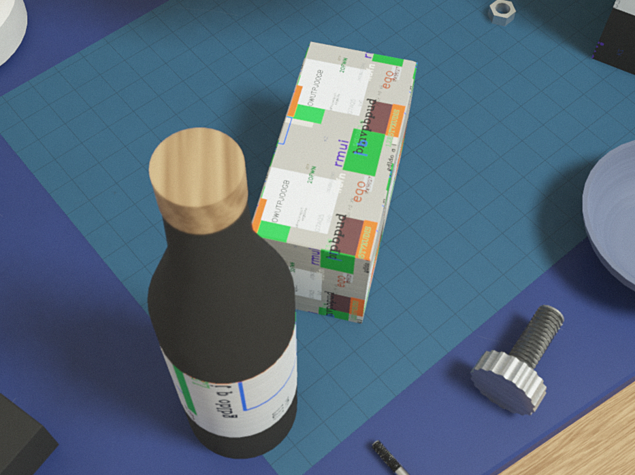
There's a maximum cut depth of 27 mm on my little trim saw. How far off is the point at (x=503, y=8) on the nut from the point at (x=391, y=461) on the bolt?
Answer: around 335 mm
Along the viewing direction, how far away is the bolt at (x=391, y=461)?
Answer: around 456 mm
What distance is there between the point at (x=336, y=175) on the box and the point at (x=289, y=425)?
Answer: around 133 mm
